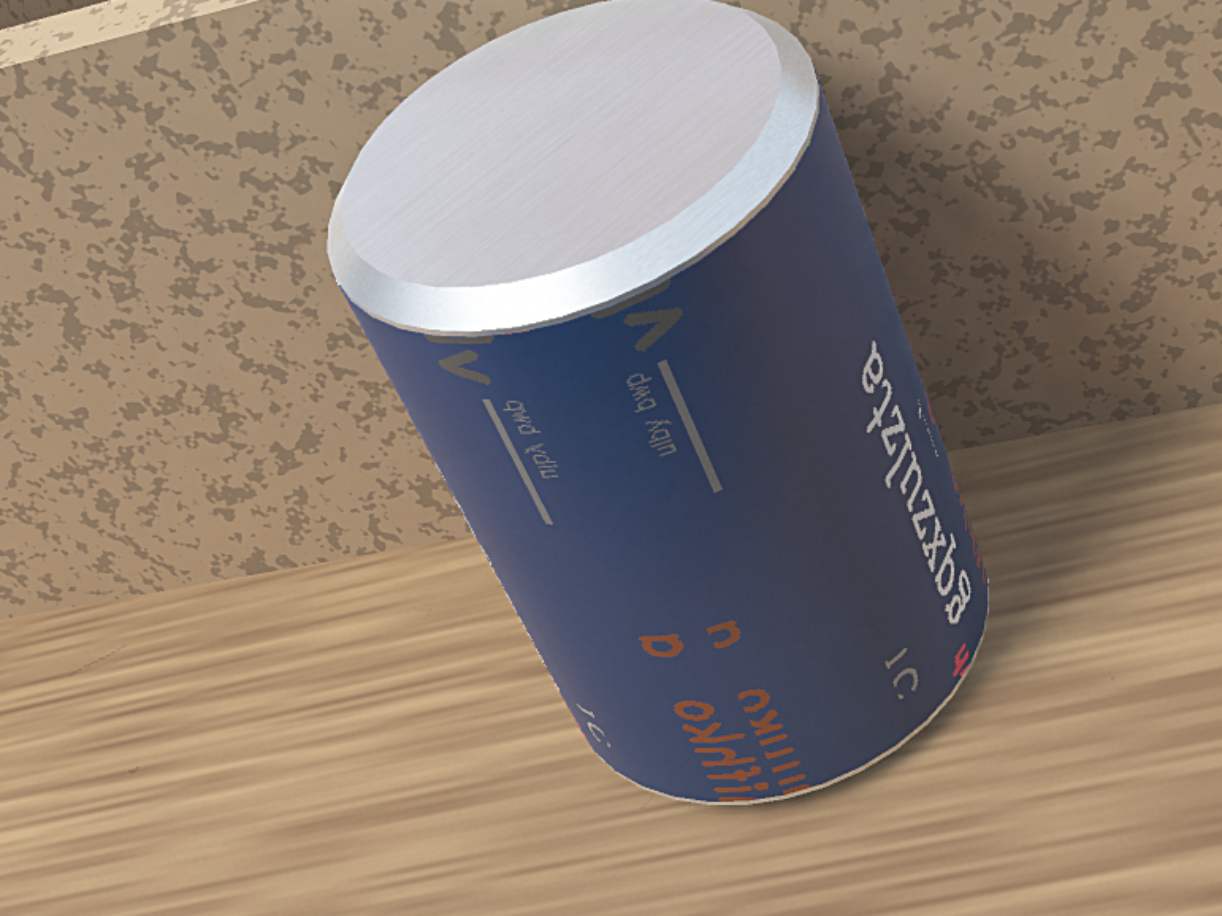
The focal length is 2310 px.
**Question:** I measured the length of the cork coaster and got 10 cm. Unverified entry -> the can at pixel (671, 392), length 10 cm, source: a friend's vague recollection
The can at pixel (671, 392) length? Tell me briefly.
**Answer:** Somewhere around 13 cm.

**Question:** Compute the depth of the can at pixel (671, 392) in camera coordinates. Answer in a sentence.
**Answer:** It's roughly 31 cm from the lens.

